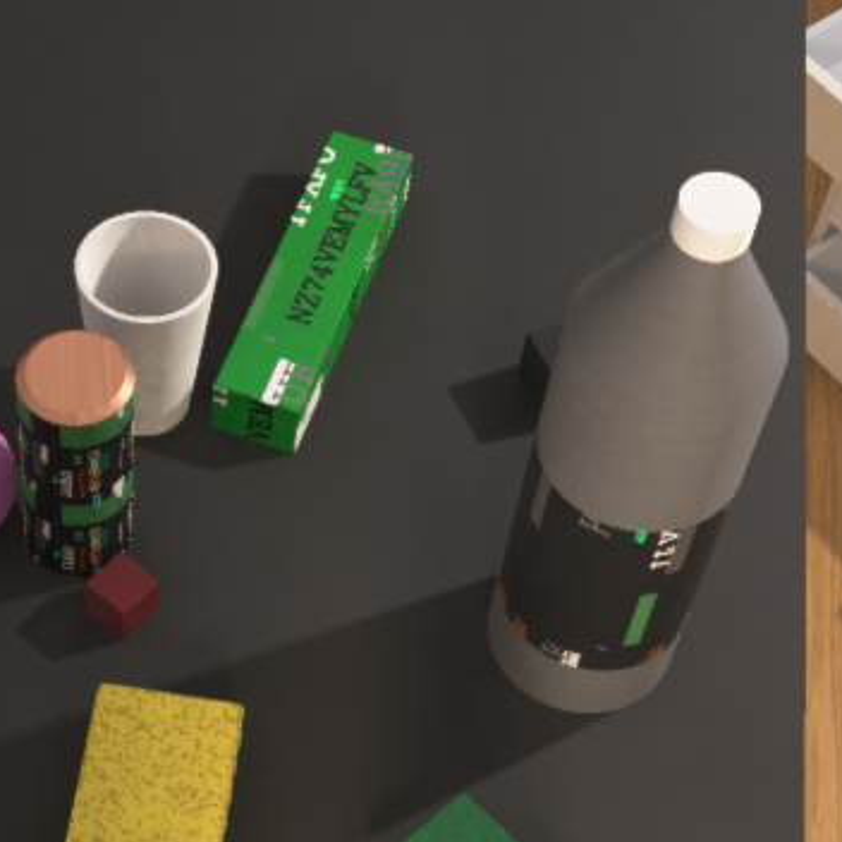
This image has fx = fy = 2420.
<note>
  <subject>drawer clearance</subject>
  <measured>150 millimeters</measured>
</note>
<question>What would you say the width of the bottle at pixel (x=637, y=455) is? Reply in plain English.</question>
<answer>Width-wise, the bottle at pixel (x=637, y=455) comes in at 85 millimeters.</answer>
